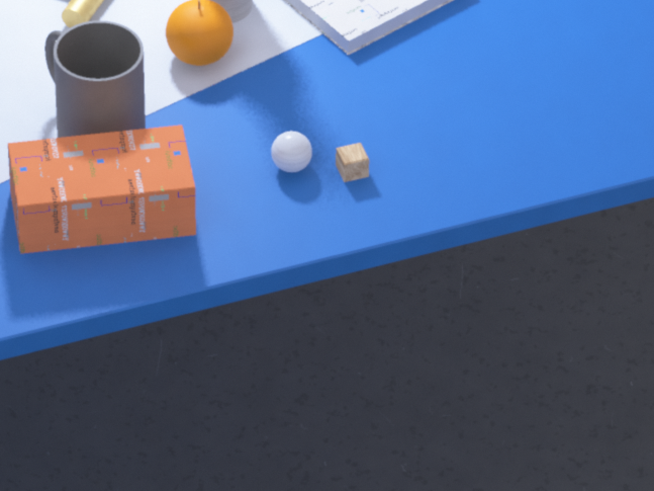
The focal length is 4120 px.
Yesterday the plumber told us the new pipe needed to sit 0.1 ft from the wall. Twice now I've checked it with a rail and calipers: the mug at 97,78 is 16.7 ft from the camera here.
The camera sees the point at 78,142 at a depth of 16.3 ft.
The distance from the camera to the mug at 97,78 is 16.7 ft.
